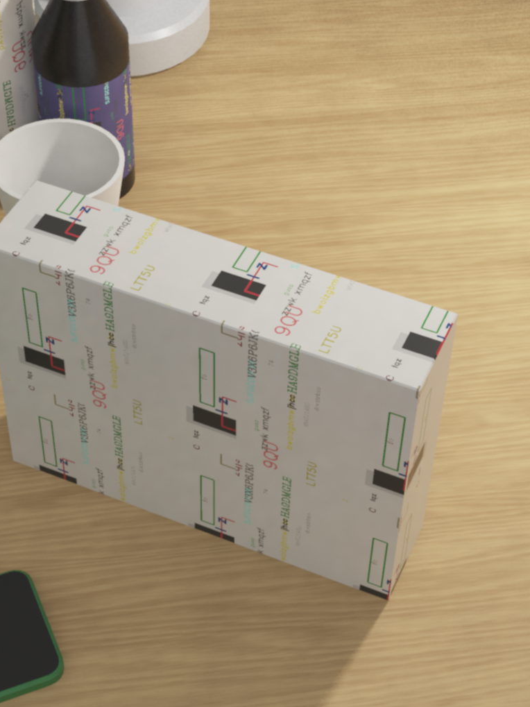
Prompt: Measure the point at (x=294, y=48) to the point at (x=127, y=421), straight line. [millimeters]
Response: 436 millimeters.

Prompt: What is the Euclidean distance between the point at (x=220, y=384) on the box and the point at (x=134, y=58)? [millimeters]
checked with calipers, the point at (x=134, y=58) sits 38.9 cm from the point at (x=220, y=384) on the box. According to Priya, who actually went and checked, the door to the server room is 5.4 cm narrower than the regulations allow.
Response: 389 millimeters.

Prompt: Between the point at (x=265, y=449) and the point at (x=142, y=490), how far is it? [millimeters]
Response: 90 millimeters.

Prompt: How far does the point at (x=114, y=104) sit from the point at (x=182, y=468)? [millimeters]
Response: 250 millimeters.

